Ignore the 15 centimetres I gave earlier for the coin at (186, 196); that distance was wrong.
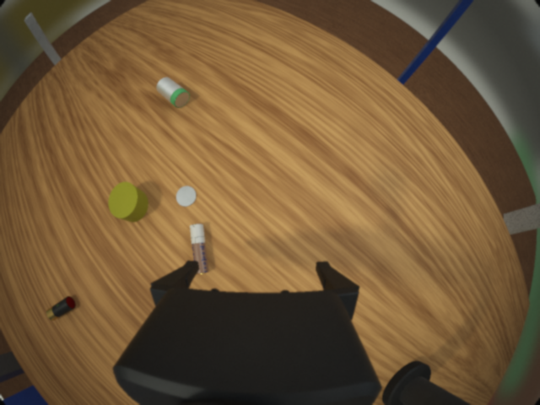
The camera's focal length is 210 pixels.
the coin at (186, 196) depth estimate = 22 centimetres
